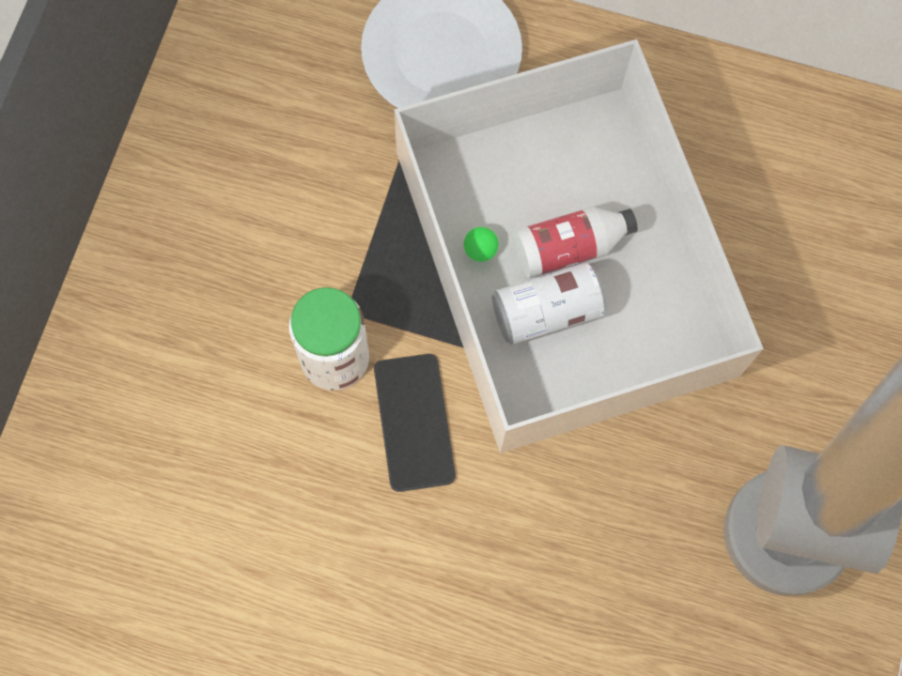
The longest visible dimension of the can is 0.4 feet.
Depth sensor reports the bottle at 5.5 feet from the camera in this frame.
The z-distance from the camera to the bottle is 5.5 feet.
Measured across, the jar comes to 0.3 feet.
